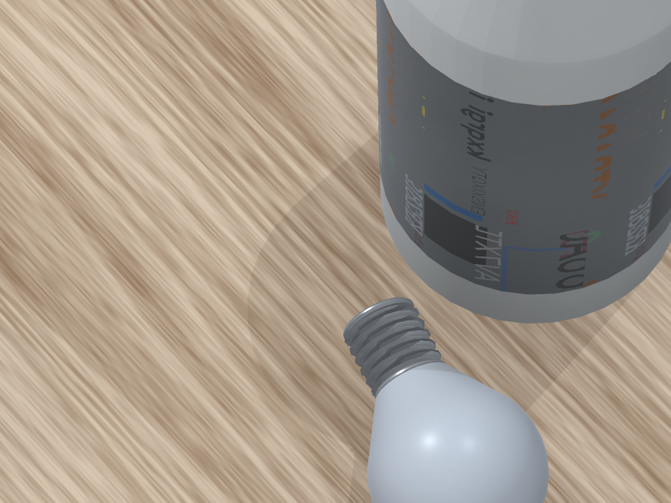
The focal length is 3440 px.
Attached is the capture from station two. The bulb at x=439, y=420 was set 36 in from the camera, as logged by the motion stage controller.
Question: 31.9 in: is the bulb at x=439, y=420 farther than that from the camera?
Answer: yes

